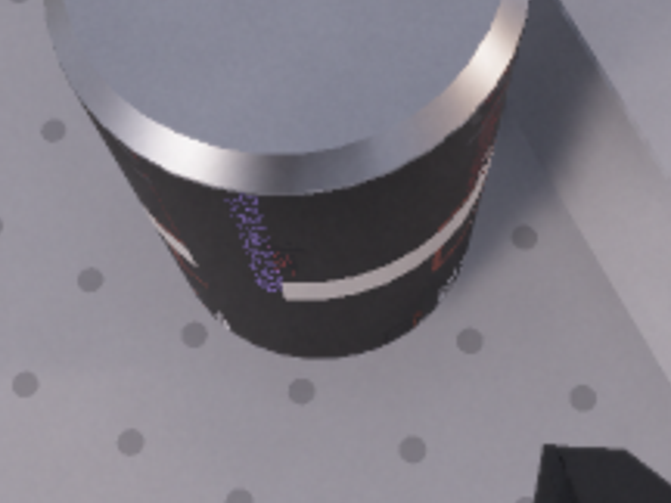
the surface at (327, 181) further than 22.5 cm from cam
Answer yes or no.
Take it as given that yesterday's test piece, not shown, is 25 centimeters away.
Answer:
No.
